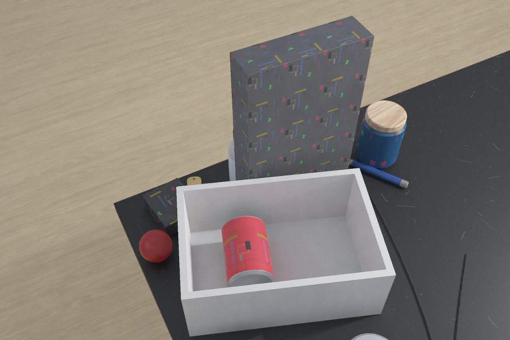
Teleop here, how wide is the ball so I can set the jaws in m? 0.053 m.
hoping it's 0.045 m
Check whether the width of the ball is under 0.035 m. Nope.
